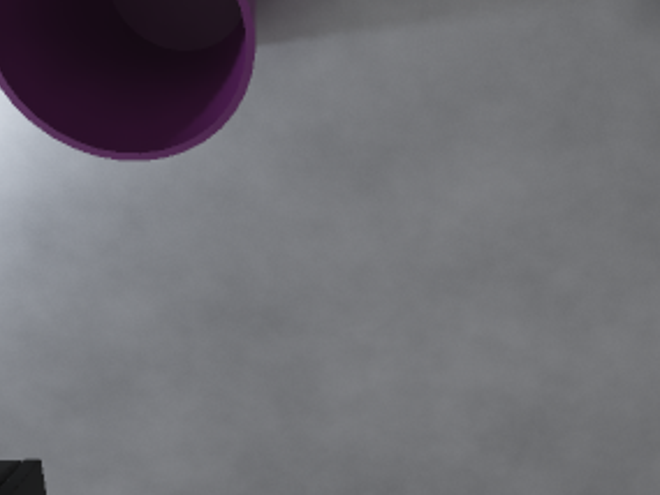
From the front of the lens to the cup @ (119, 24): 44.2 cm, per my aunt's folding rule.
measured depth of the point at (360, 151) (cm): 47.1
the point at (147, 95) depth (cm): 41.2
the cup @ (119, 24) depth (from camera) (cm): 44.2
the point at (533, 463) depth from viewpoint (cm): 55.4
